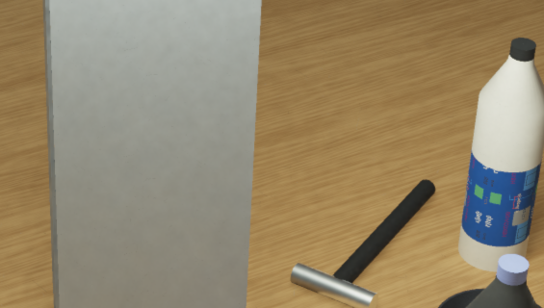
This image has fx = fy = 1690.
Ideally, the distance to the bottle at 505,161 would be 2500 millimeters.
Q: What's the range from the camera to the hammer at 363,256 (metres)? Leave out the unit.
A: 2.12
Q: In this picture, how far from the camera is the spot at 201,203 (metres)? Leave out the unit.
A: 1.58
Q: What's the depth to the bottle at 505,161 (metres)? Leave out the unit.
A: 2.05
